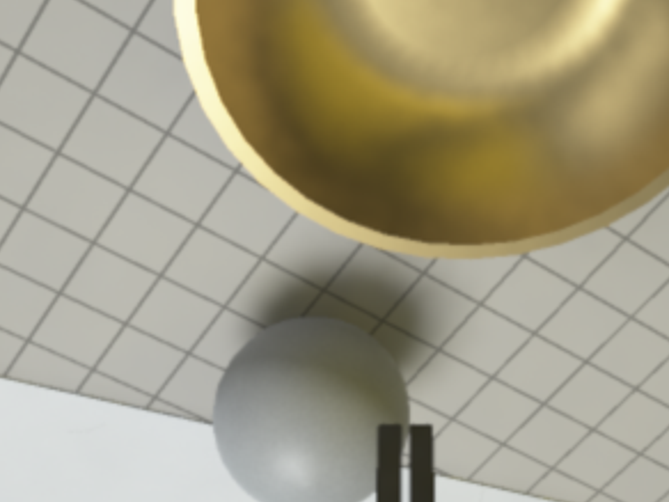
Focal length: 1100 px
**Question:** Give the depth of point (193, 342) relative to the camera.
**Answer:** 239 millimetres

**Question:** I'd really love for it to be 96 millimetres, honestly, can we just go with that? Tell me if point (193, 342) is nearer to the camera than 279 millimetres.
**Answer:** yes

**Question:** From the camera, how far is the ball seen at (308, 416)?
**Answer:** 205 millimetres

